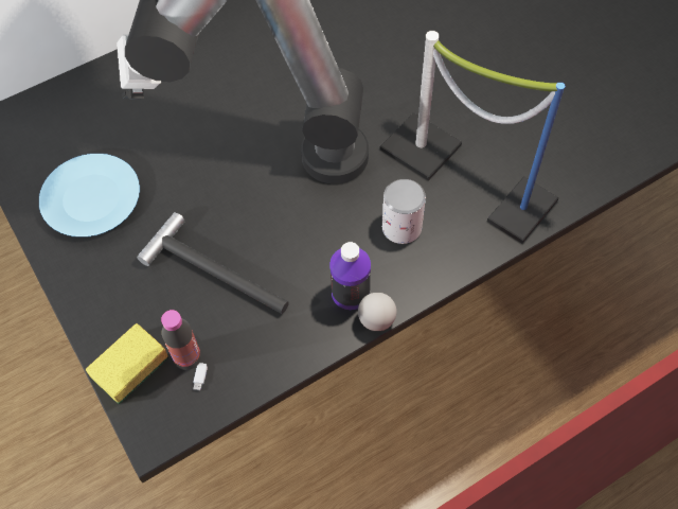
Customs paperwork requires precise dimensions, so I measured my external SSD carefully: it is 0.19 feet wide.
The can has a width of 0.2 feet.
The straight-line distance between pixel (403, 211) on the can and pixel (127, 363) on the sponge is 1.8 feet.
